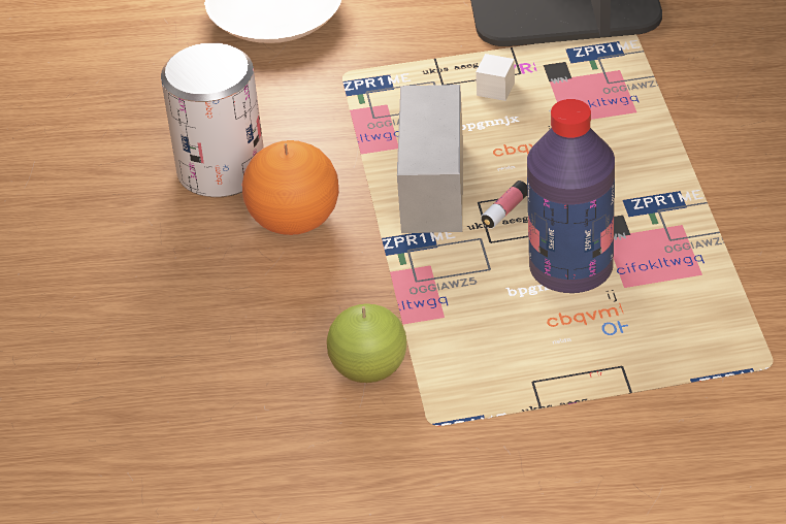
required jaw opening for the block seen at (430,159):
0.05 m.
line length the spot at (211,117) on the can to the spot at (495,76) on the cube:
0.26 m.
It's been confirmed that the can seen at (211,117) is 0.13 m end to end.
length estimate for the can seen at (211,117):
0.13 m.
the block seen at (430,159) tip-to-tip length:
0.13 m.
